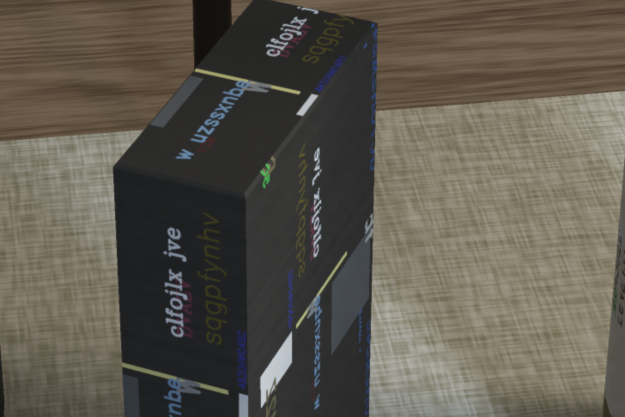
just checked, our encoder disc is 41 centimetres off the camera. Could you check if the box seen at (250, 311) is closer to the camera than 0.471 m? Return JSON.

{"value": false}

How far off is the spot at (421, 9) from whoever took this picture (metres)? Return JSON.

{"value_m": 2.285}

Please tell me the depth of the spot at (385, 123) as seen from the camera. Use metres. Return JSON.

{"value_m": 1.011}

